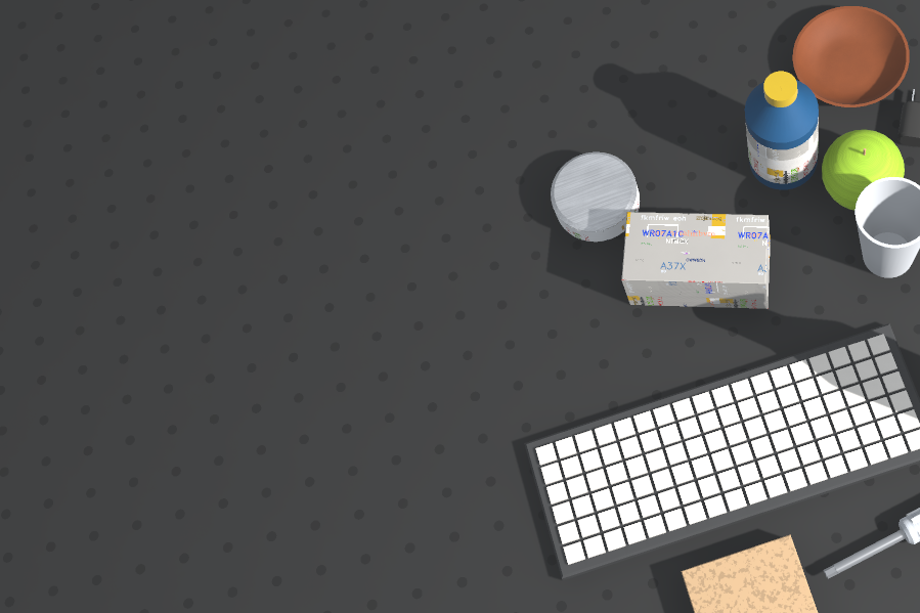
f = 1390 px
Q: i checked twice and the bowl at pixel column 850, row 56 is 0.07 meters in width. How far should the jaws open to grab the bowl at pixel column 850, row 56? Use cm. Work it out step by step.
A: True size ≈ 7.0 cm (as stated)
Answer: 7.0 cm
